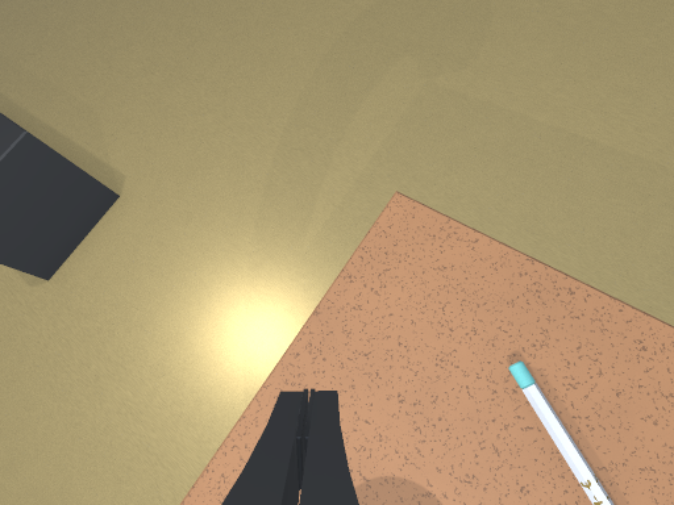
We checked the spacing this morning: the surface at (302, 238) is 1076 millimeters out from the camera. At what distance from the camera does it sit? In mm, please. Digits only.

1076

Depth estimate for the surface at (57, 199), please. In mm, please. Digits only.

1108

